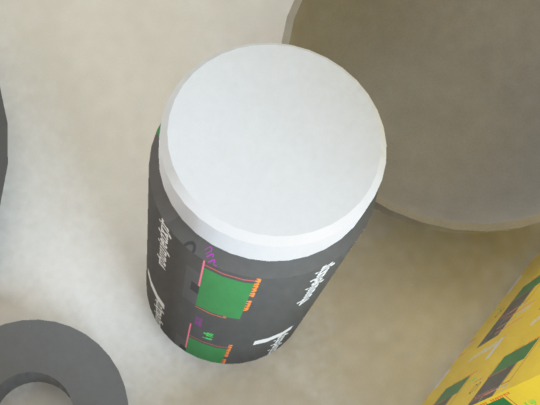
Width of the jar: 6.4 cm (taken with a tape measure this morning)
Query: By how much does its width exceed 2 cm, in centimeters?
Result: 4.4
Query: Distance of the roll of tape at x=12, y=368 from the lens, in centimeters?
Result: 32.7
